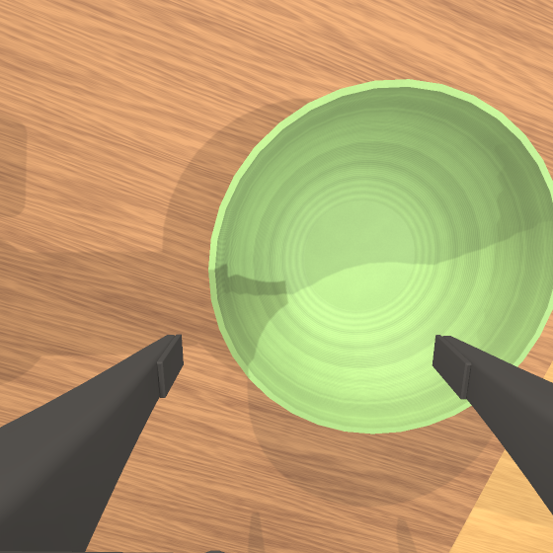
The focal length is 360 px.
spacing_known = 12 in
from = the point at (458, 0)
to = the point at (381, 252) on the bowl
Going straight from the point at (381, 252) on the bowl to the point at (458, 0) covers 12 in.
